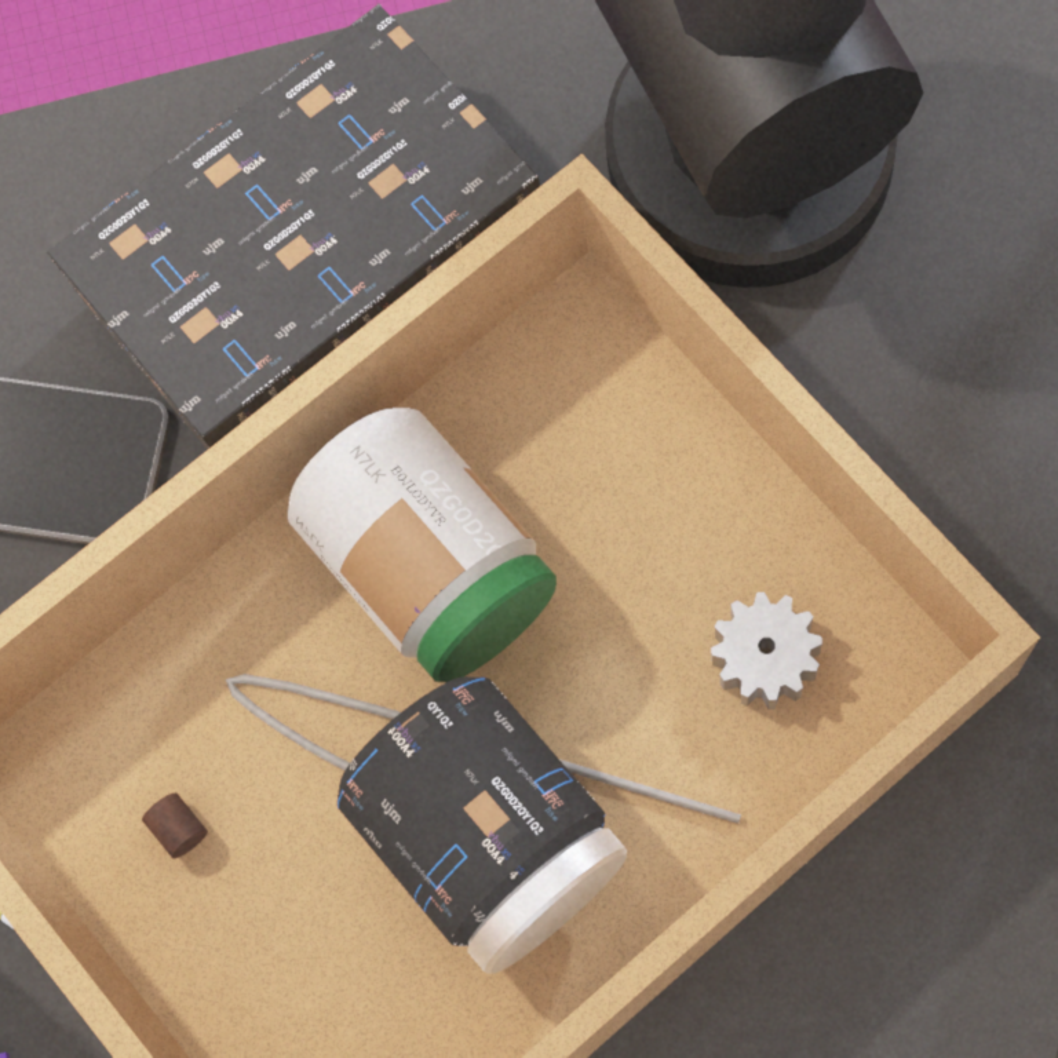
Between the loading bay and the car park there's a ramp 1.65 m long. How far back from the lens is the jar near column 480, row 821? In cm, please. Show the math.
Physical span ≈ 11.5 cm
Endpoints: (391, 719), (565, 922)
Apparent span = √((565 - 391)² + (922 - 719)²) = 267 px
Focal length ≈ 2150 px
Depth = focal length × physical span / apparent span = 2150 × 11.5 / 267 = 92.6 cm
